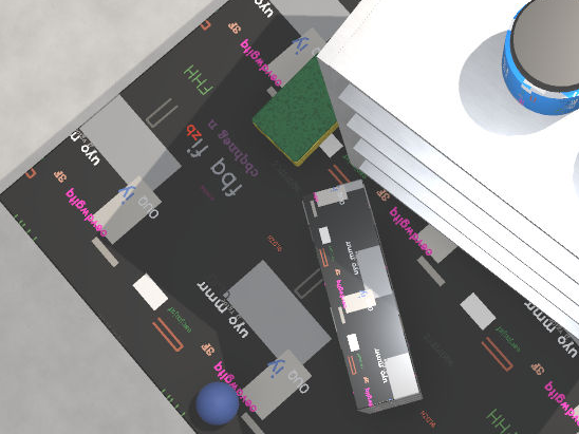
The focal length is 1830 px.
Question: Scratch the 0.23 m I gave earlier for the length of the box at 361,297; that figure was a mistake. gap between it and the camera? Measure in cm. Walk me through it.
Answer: Physical span: about 19.6 cm
Edge pixels: (331, 186), (390, 407)
Span in the image = sqrt((390 - 331)^2 + (407 - 186)^2) = 229 px
Distance from the camera = focal length * physical span / span in the image = 1830 * 19.6 / 229 = 156.6 cm
